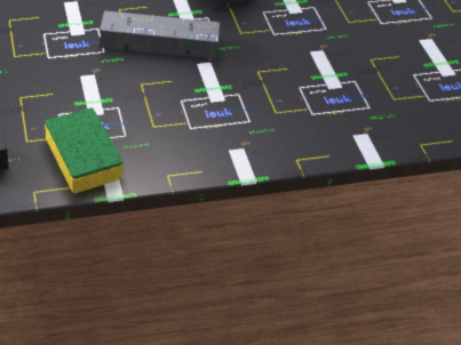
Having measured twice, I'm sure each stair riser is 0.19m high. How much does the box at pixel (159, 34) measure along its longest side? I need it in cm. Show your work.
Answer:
Depth ≈ 133.6 cm
Edges: (101, 29), (217, 40)
Size in pixels = √((217 - 101)² + (40 - 29)²) = 117 px
Focal length ≈ 890 px
Real size = depth × size in pixels / focal length = 133.6 × 117 / 890 = 17.6 cm
